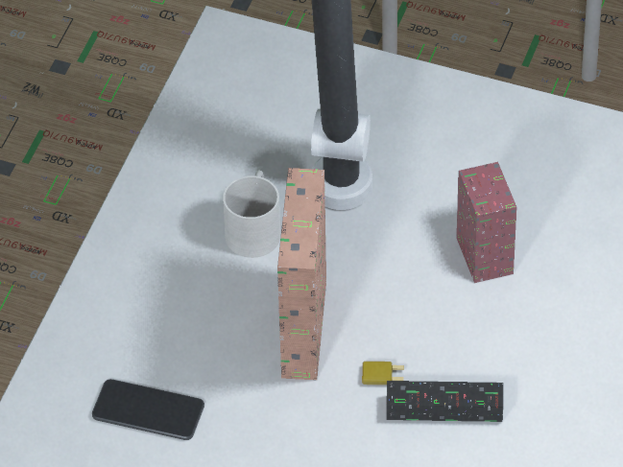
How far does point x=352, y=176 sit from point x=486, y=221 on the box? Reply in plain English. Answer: The segment joining point x=486, y=221 on the box and point x=352, y=176 has a length of 0.9ft.
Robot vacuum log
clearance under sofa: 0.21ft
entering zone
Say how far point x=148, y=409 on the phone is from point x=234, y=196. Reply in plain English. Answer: The distance from point x=148, y=409 on the phone to point x=234, y=196 is 1.3ft.
